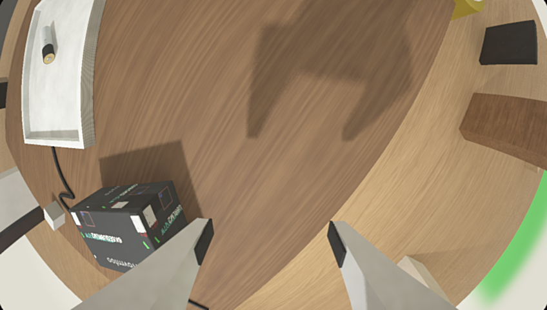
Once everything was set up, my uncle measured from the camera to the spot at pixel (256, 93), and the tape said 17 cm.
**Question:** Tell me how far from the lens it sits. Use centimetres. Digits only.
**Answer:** 17

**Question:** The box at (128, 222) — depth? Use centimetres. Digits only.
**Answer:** 12.8

